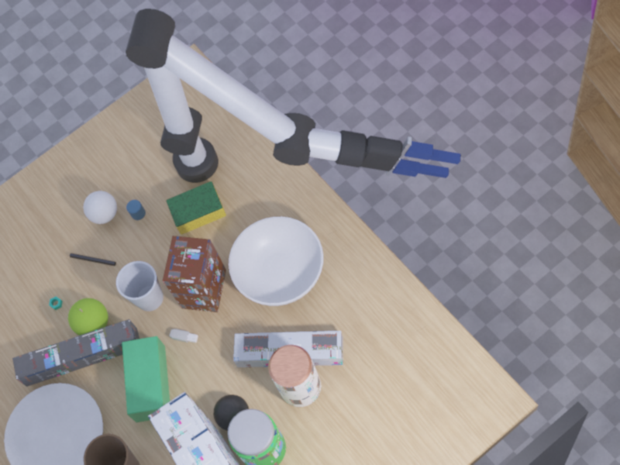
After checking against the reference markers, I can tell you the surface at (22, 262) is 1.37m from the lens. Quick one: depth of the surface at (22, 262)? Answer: It's 1.37m, as stated.
